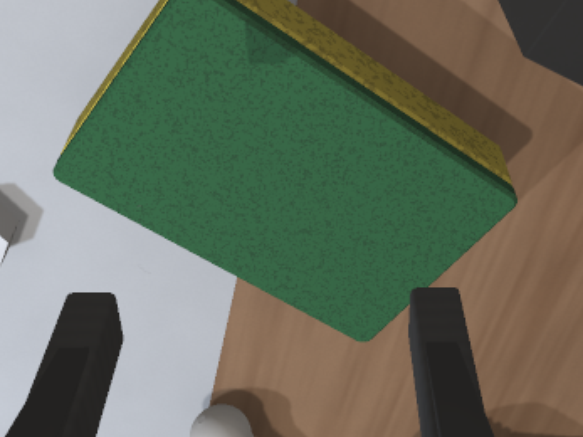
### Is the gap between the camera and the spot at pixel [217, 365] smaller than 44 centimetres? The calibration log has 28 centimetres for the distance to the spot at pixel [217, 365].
yep

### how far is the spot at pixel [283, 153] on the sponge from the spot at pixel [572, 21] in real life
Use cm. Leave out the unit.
7.5

